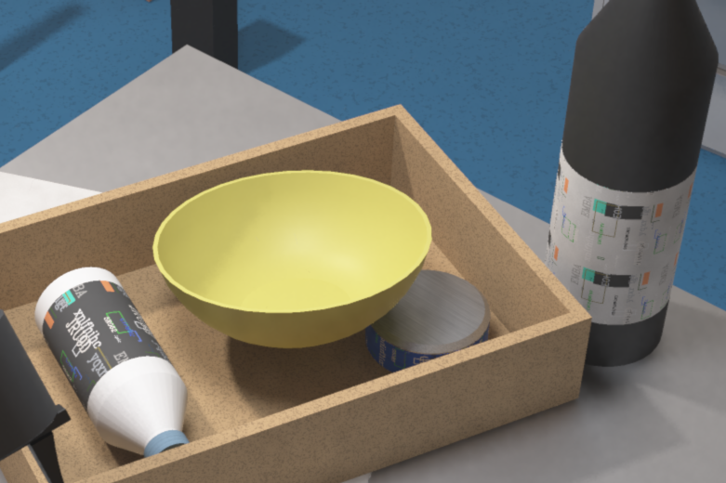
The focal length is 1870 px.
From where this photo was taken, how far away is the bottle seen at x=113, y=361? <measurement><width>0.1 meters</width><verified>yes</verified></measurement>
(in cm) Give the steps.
Physical span = 10.0 cm (your figure)
Edges: (74, 389), (156, 340)
Apparent span = √((156 - 74)² + (389 - 340)²) = 96 px
Depth = focal length × physical span / apparent span = 1870 × 10.0 / 96 = 194.8 cm
